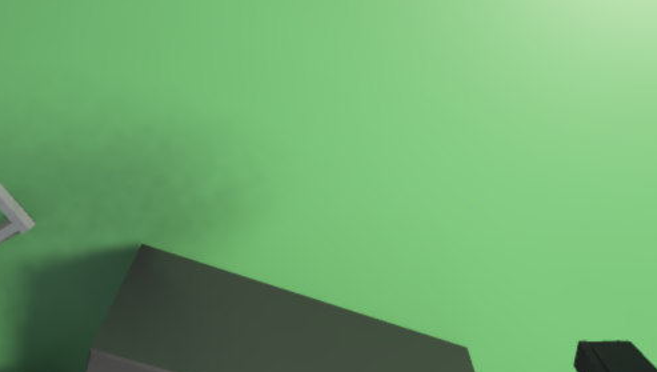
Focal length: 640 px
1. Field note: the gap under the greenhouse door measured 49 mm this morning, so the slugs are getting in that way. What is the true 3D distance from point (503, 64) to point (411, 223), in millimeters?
60 mm
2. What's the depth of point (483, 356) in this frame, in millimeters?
247 mm
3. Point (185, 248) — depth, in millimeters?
226 mm
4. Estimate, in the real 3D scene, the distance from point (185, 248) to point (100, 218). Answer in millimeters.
31 mm
